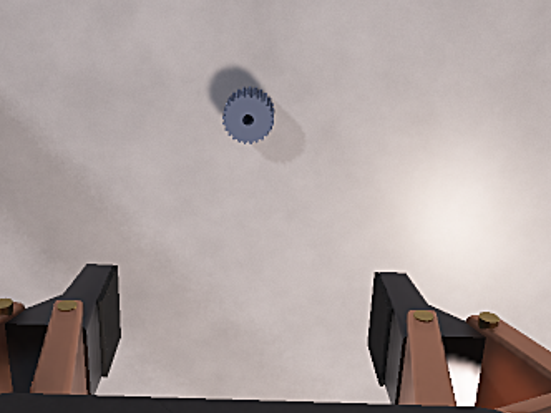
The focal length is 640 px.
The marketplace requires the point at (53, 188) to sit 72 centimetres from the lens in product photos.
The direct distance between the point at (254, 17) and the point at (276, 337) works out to 21.9 centimetres.
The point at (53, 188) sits 40.7 centimetres from the camera.
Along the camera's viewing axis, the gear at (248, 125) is 36.7 centimetres out.
